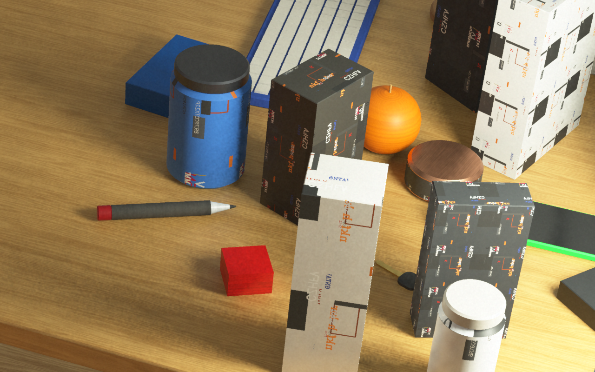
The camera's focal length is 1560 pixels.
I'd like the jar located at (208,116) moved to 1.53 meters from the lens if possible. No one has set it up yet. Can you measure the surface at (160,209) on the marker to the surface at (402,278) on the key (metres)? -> From the surface at (160,209) on the marker to the surface at (402,278) on the key it is 0.27 meters.
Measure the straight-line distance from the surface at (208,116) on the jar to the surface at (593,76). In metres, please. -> Measured point to point, the surface at (208,116) on the jar and the surface at (593,76) are 0.57 meters apart.
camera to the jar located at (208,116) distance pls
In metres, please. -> The jar located at (208,116) sits 1.63 meters from the camera.
